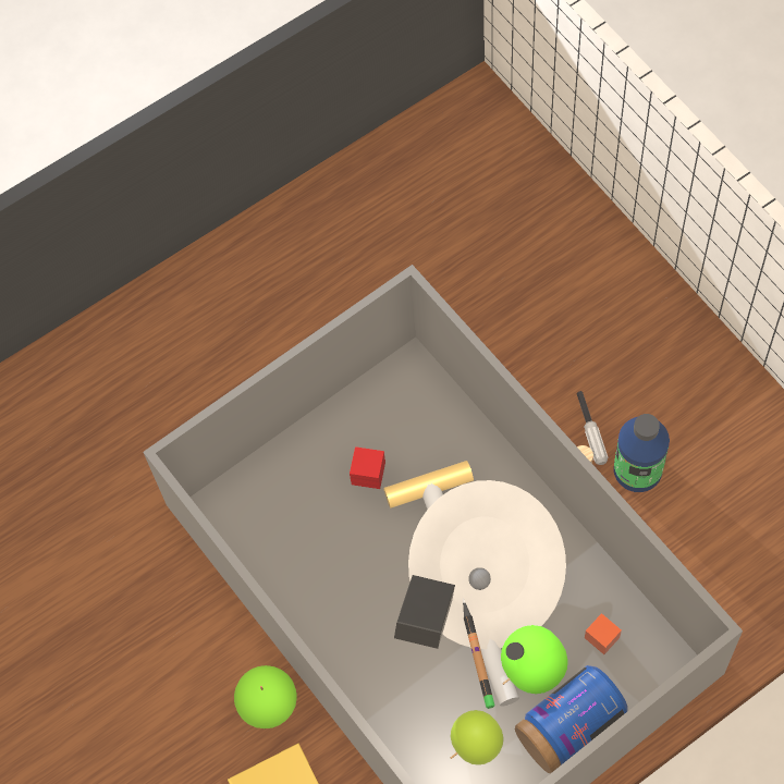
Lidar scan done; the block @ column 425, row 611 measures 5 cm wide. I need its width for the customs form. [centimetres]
5 cm.
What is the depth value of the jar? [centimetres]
194 cm.
